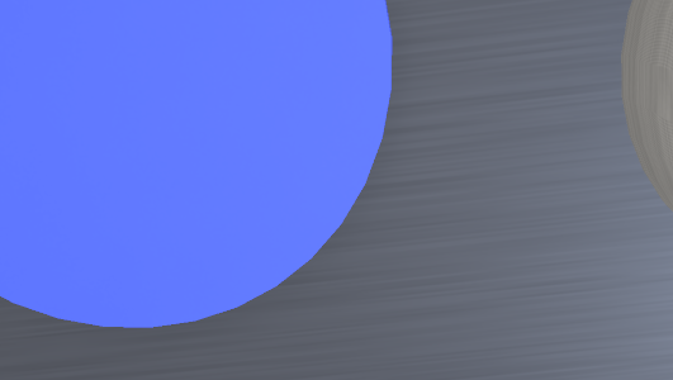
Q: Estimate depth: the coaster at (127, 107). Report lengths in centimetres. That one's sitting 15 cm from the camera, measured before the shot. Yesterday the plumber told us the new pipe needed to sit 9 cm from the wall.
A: 15
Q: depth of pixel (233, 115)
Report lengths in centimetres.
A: 14.8
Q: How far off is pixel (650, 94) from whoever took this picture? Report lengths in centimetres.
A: 12.4
